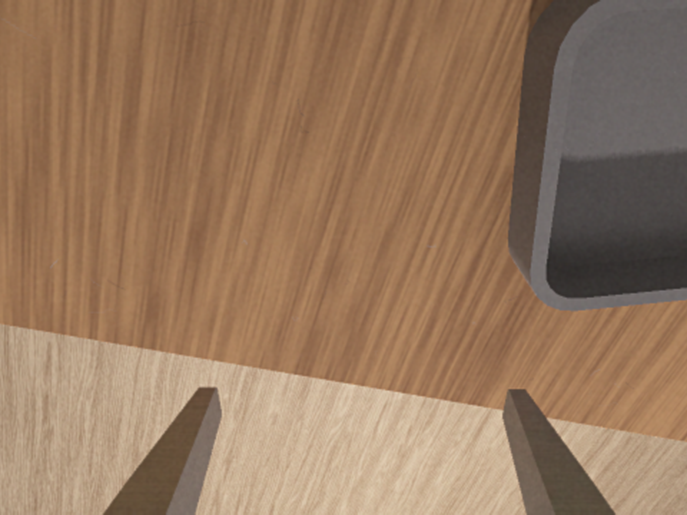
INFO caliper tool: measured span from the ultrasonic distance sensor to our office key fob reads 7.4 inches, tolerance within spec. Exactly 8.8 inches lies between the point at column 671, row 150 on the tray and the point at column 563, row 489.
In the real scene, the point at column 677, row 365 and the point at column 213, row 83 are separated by 14.4 inches, point to point.
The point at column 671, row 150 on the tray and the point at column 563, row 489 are 8.8 inches apart.
